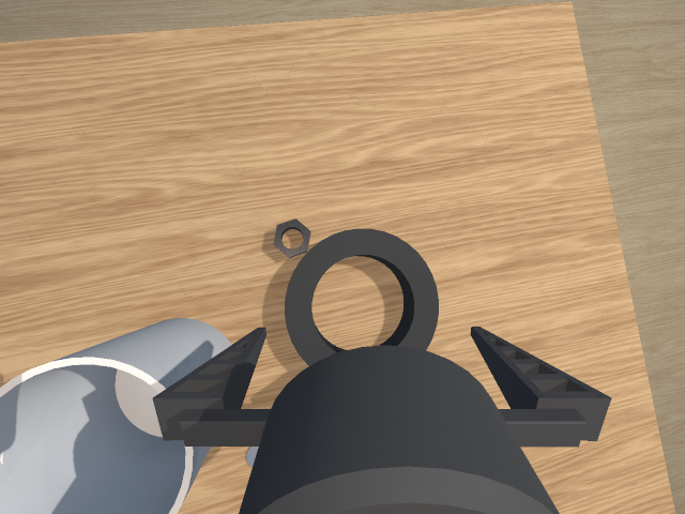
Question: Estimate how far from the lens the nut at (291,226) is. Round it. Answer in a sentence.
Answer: Along the camera's viewing axis, the nut at (291,226) is 23 cm out.

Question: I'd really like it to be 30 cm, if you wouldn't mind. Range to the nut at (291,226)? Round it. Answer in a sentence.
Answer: The nut at (291,226) is at a depth of 23 cm.

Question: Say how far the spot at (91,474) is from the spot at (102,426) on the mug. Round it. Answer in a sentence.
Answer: The 3D distance between the spot at (102,426) on the mug and the spot at (91,474) comes to 3 cm.

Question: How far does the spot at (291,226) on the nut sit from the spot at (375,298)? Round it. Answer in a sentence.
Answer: Measured in 3D, the distance from the spot at (291,226) on the nut to the spot at (375,298) is 9 cm.

